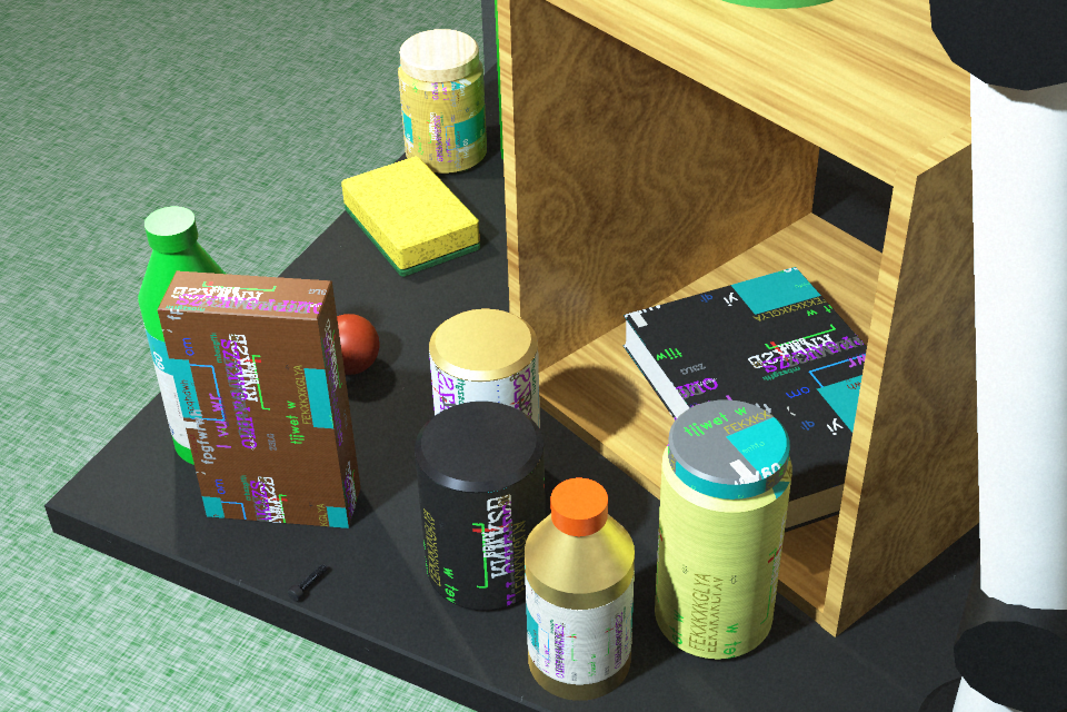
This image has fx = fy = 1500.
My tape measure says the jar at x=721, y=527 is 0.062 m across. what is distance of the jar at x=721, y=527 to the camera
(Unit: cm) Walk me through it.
True size = 6.2 cm (your figure)
Opposite edges: (659, 524), (783, 534)
Size in the image = √((783 - 659)² + (534 - 524)²) = 124 px
Depth = focal length · true size / size in the image = 1500 · 6.2 / 124 = 75.0 cm
